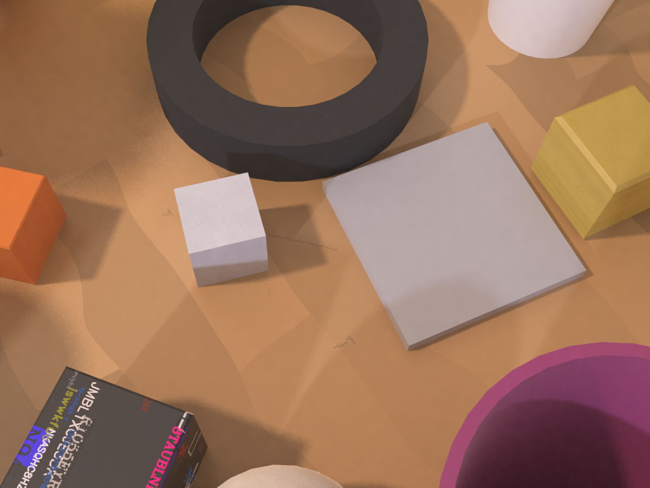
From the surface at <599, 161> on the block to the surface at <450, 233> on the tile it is 6 cm.
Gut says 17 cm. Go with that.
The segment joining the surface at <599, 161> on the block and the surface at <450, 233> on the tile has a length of 6 cm.
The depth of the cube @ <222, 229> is 26 cm.
